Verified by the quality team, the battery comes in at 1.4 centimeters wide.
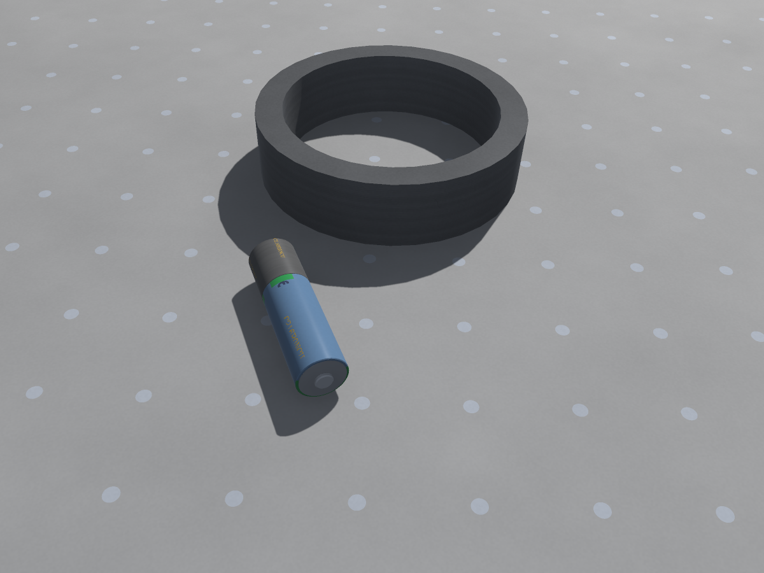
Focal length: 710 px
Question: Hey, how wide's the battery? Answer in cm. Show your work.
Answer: Real size = 1.4 cm (as stated)
There's nothing to calculate: the width is 1.4 cm.
